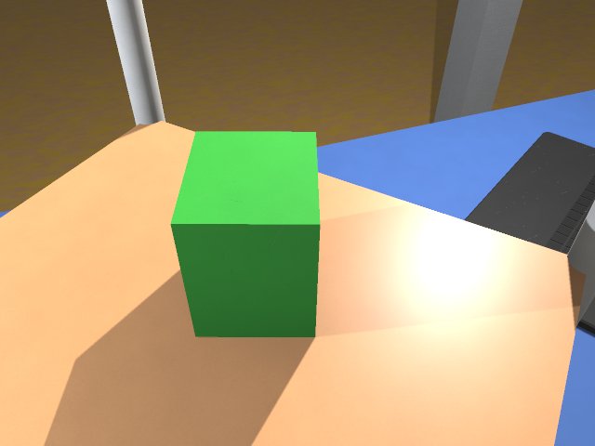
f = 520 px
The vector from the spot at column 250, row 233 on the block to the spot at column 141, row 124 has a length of 193 millimetres.
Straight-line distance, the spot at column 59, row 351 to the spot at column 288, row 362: 91 millimetres.
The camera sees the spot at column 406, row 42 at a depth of 2686 millimetres.
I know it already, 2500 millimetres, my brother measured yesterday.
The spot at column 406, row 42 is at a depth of 2500 millimetres.
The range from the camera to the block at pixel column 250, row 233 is 160 millimetres.
